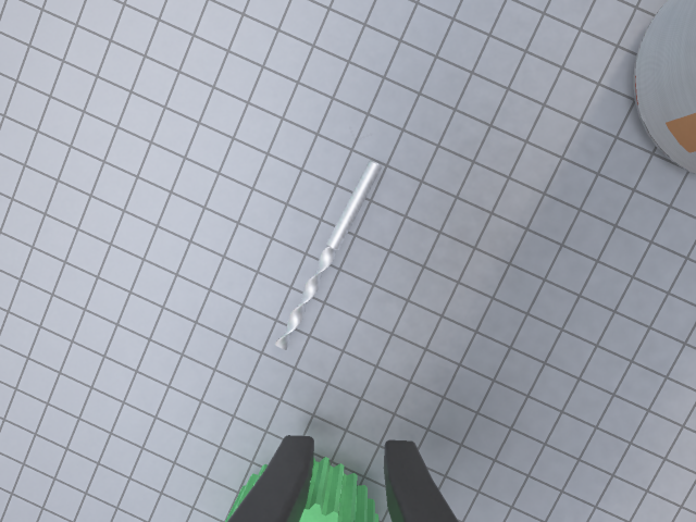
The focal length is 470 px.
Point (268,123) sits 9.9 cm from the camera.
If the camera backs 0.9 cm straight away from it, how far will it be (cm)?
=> 10.8 cm.
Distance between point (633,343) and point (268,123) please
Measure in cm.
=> Approx. 8.9 cm.
